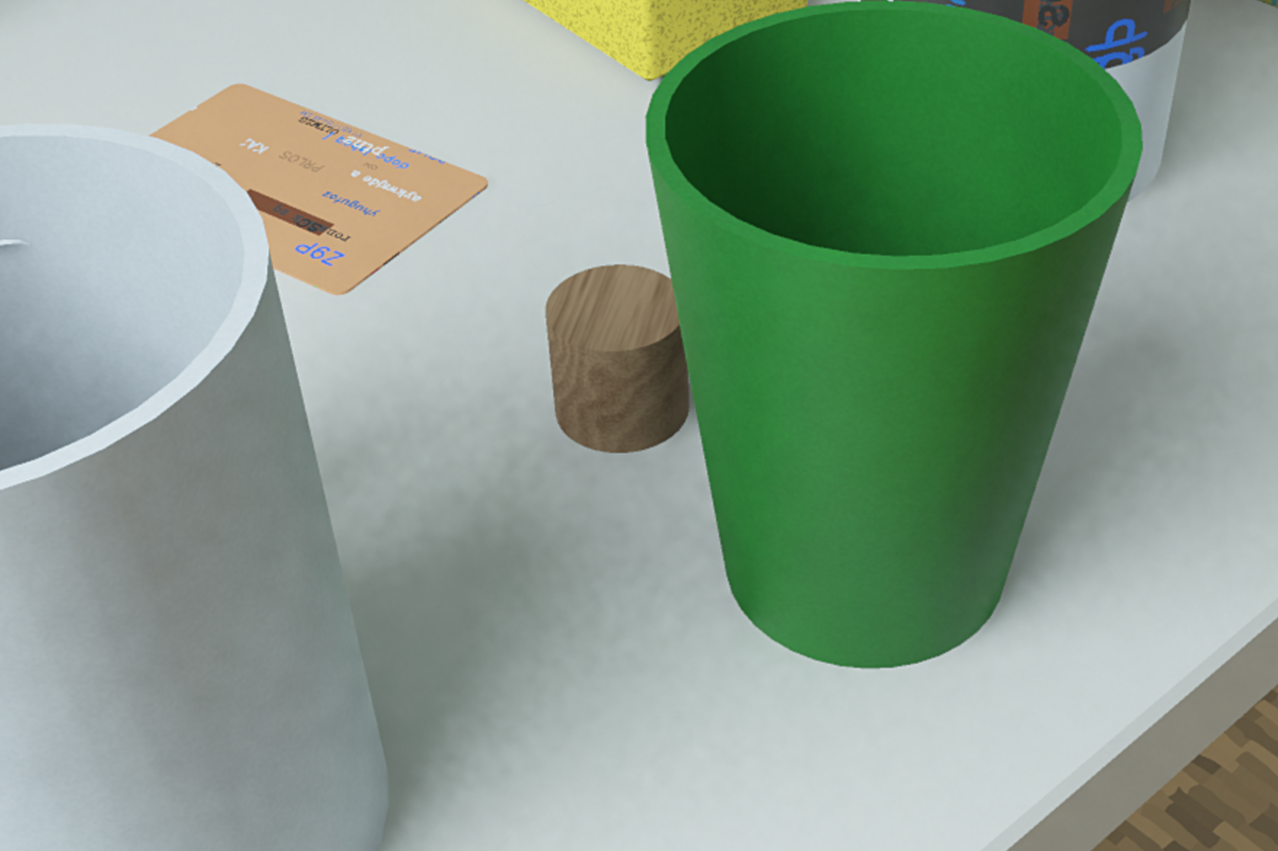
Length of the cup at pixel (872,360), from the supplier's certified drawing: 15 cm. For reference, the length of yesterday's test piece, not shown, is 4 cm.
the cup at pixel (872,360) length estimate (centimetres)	15
